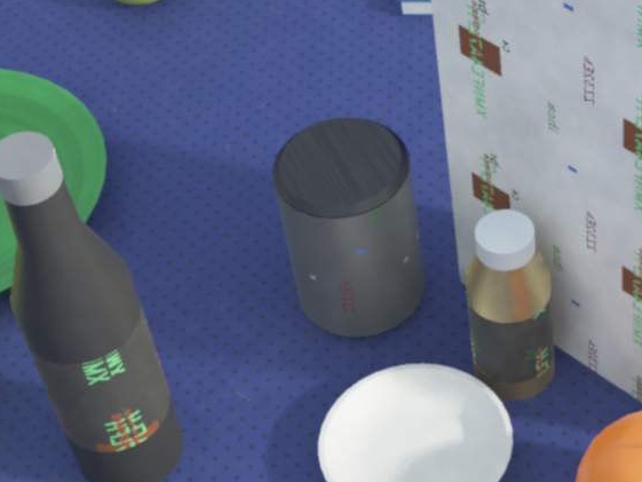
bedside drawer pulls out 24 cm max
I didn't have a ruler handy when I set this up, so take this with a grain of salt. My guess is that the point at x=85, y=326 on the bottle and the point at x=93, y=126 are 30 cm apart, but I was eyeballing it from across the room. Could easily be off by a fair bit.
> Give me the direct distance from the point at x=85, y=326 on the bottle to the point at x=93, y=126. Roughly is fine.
29 cm
